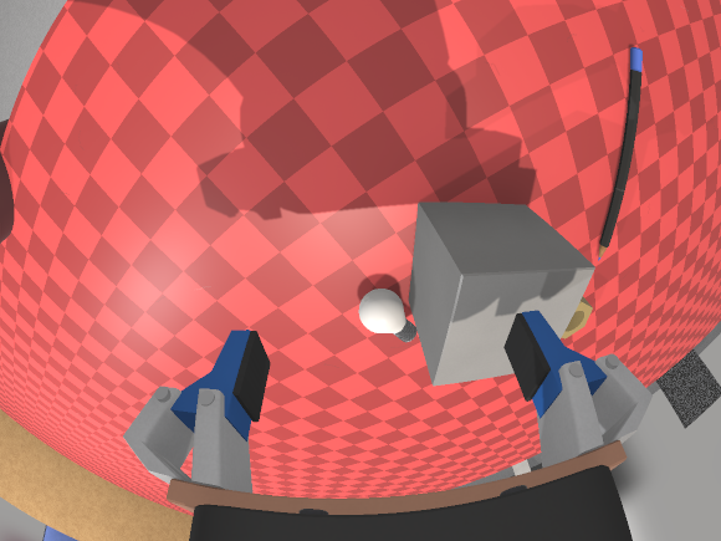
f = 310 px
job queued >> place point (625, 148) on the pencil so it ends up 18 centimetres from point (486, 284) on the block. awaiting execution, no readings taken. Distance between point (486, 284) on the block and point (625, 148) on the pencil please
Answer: 13.9 centimetres
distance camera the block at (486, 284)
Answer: 9.6 centimetres
